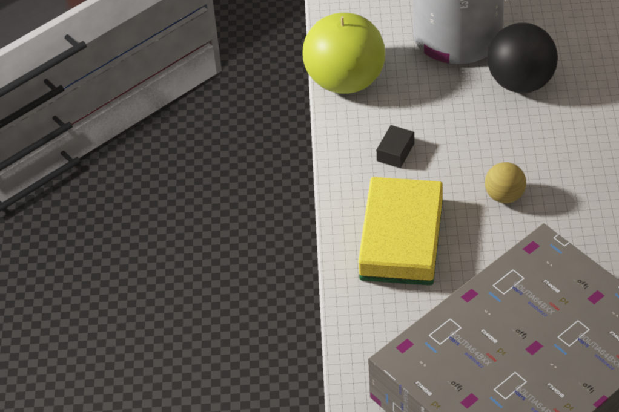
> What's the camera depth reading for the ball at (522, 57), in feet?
5.2
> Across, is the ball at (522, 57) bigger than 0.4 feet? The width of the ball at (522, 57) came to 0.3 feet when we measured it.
No.
